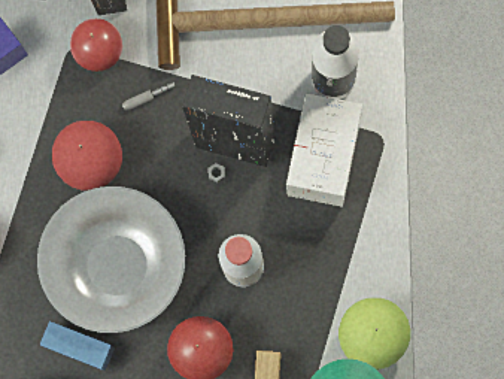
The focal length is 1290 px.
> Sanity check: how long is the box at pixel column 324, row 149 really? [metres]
Roughly 0.12 m at its longest.
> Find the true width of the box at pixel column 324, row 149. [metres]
The box at pixel column 324, row 149: about 0.07 m.
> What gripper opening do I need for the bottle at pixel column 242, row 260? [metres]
That'd be about 0.05 m.
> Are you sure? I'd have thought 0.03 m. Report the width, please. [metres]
Close to 0.05 m.
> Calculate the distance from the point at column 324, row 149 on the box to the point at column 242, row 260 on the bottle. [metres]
0.18 m
